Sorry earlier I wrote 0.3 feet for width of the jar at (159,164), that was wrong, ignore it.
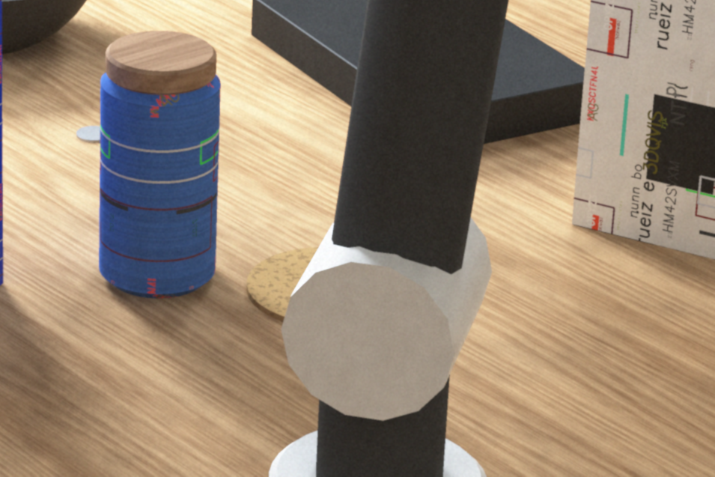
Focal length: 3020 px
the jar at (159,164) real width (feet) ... 0.2
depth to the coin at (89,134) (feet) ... 6.5
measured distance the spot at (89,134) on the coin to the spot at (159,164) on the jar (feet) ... 0.8
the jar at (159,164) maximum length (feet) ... 0.5
